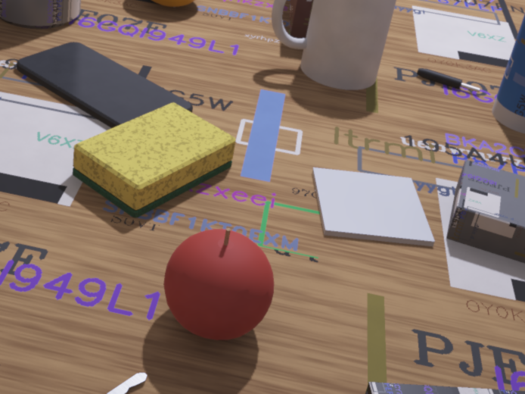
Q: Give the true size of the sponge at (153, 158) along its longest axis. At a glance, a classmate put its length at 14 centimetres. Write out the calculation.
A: Depth: about 59.6 cm
Edge pixels: (90, 187), (222, 130)
Apparent span = sqrt((222 - 90)^2 + (187 - 130)^2) = 144 px
Focal length: about 830 px
Actual span = depth * apparent span / focal length = 59.6 * 144 / 830 = 10.3 cm
